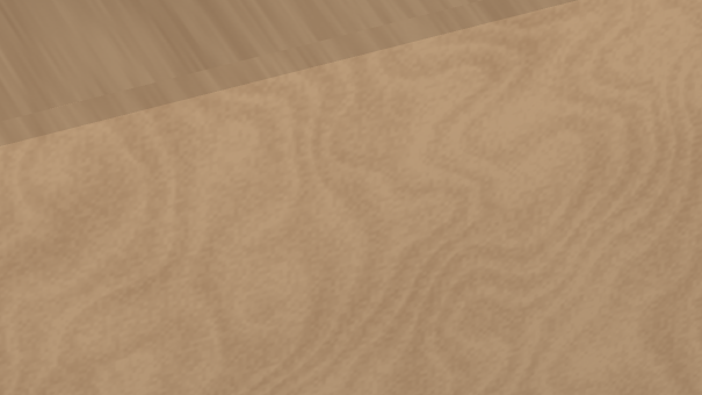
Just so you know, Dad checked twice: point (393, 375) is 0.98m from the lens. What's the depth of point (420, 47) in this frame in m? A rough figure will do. 0.93m
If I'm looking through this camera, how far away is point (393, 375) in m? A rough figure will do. 0.98m
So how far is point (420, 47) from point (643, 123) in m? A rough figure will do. 0.06m
